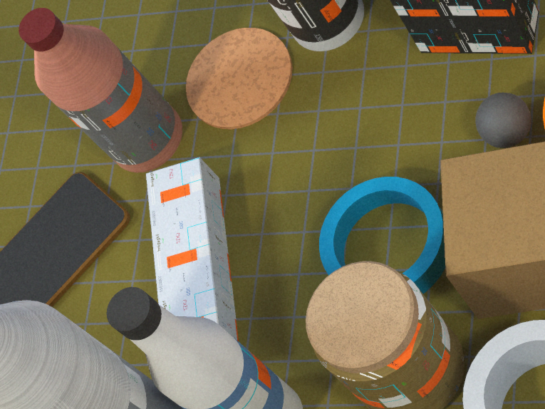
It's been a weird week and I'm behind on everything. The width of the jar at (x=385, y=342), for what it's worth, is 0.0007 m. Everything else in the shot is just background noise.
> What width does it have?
Roughly 0.08 m. The 0.0007 m figure must have the wrong number or unit.
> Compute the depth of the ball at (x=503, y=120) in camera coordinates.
1.24 m
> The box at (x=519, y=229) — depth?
1.15 m
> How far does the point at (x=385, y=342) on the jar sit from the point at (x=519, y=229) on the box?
0.13 m
